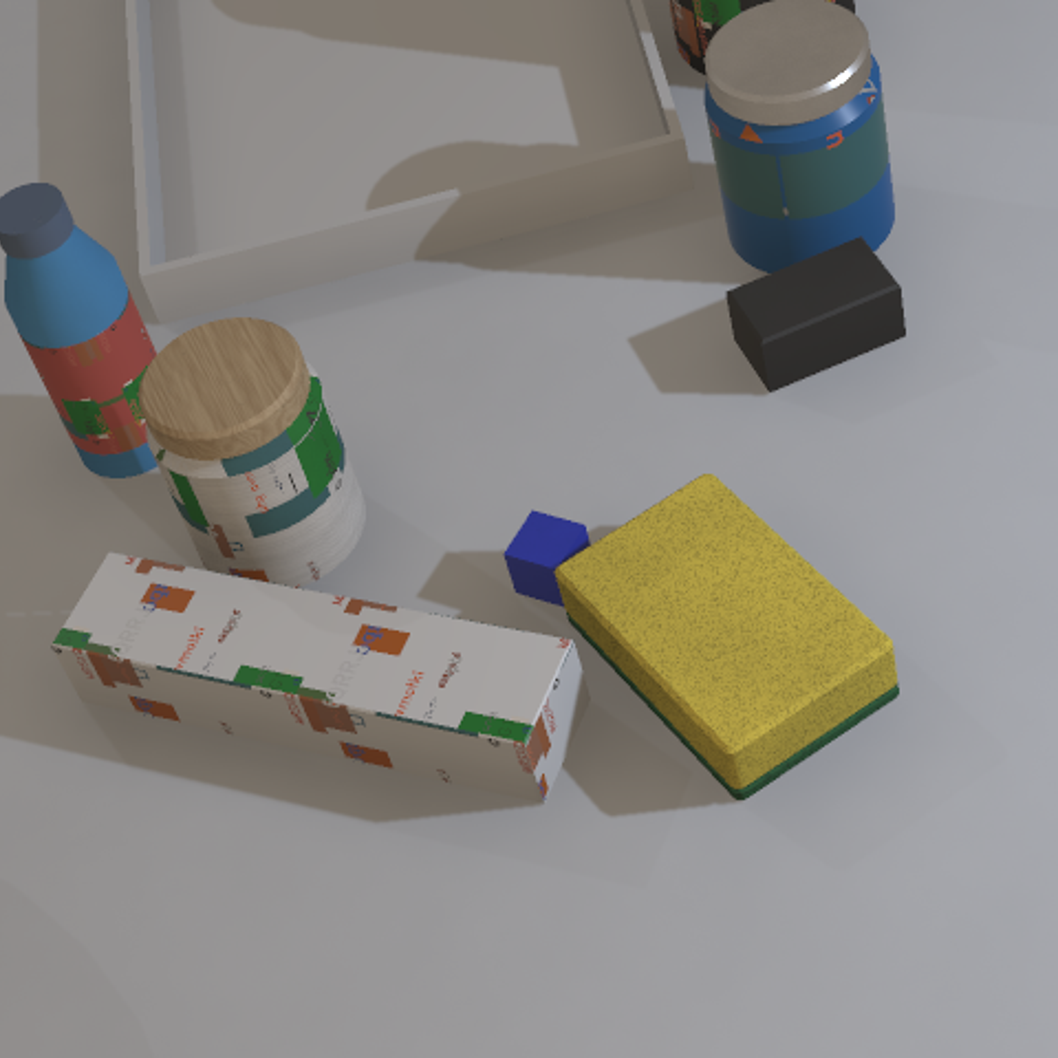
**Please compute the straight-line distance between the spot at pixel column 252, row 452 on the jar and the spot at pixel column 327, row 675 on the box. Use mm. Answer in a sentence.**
The distance from the spot at pixel column 252, row 452 on the jar to the spot at pixel column 327, row 675 on the box is 90 mm.

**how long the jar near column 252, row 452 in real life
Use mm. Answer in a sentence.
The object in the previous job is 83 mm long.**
The span of the jar near column 252, row 452 along its longest direction is 107 mm.

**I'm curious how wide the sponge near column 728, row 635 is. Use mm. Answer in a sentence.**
Measured across, the sponge near column 728, row 635 comes to 77 mm.

